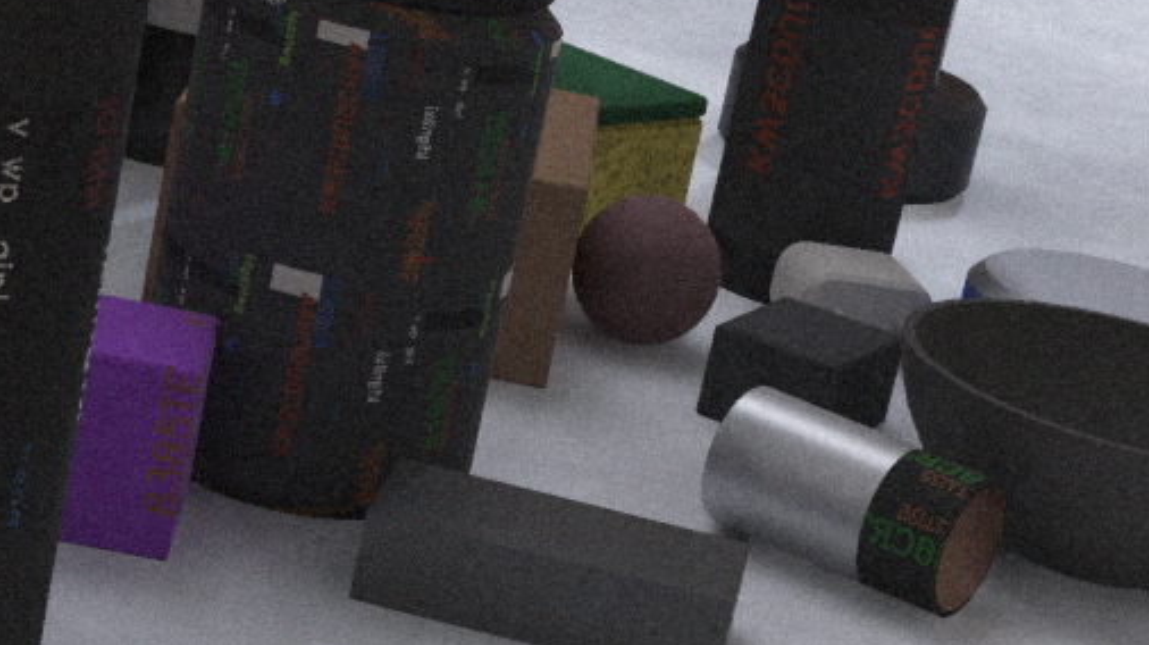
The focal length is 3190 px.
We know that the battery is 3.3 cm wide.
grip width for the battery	3.3 cm
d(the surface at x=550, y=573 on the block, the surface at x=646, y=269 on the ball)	20.9 cm
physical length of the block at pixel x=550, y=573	7.9 cm
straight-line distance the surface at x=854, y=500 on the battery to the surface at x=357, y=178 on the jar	13.8 cm
